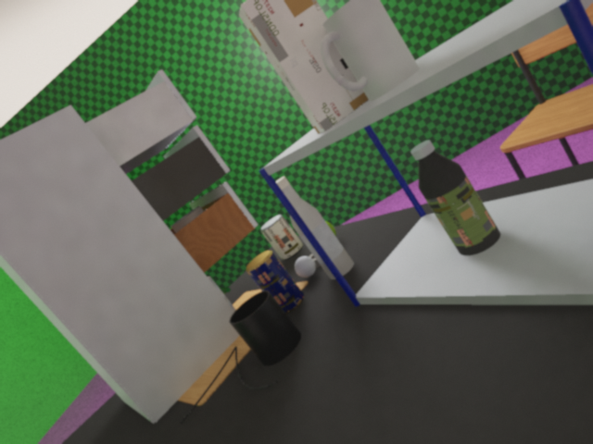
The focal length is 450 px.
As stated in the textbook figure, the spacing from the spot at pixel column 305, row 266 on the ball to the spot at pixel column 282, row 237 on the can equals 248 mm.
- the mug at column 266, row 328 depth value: 743 mm
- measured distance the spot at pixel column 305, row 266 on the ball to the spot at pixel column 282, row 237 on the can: 248 mm
